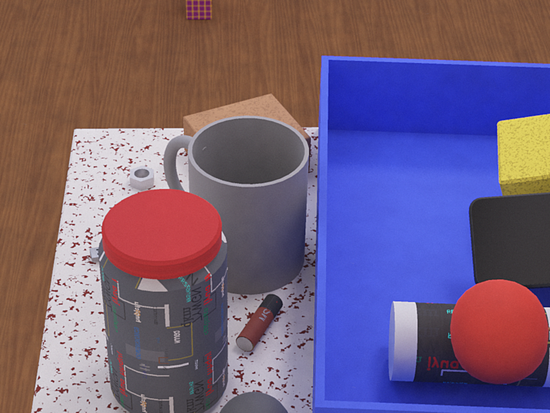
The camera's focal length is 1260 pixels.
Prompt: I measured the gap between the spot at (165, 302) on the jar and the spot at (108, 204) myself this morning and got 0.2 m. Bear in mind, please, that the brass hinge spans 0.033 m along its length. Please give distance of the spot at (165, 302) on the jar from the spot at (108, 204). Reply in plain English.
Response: The vector from the spot at (165, 302) on the jar to the spot at (108, 204) has a length of 0.2 m.

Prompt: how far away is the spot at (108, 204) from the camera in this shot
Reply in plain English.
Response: In camera coordinates, the spot at (108, 204) has a depth of 0.75 m.

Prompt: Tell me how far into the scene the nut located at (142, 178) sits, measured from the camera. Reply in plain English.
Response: The nut located at (142, 178) has a depth from the camera of 0.76 m.

